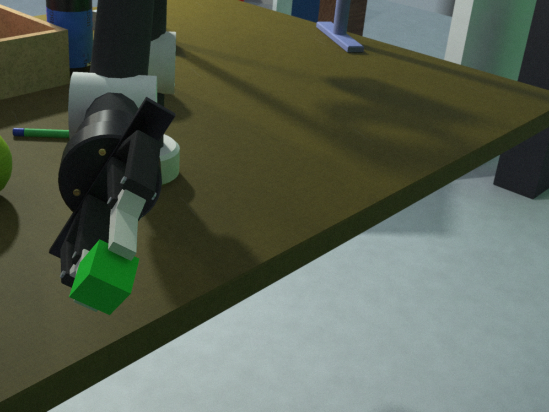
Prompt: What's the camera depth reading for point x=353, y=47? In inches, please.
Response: 51.8

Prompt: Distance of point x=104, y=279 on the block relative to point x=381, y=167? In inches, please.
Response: 21.9

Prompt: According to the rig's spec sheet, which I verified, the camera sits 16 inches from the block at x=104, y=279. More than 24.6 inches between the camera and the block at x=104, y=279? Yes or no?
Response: No.

